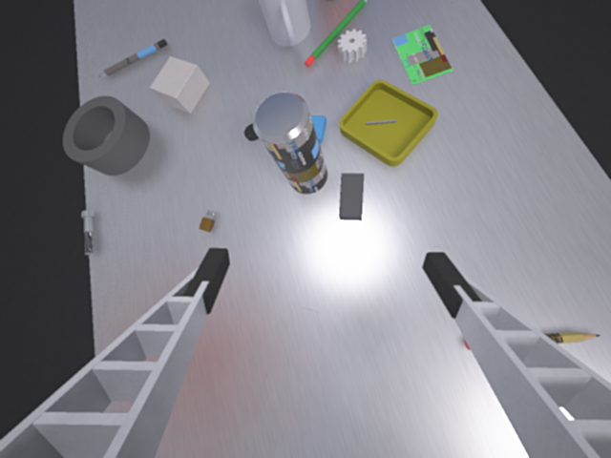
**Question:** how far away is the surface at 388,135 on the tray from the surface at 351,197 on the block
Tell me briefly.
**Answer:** 0.102 metres

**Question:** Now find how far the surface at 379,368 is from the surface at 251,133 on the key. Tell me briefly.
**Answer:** My estimate is 0.352 metres.

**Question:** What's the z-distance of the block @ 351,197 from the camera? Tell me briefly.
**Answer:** 0.328 metres, roughly.

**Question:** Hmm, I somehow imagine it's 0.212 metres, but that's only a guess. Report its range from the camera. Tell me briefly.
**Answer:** Maybe 0.328 metres.

